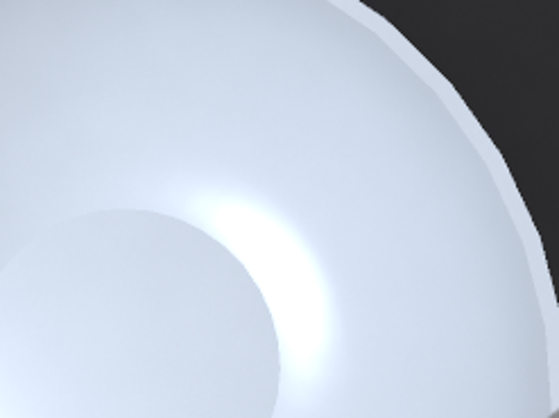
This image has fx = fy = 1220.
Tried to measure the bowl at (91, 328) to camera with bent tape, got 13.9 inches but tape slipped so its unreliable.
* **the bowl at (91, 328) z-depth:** 11.1 inches
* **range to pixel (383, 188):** 10.2 inches
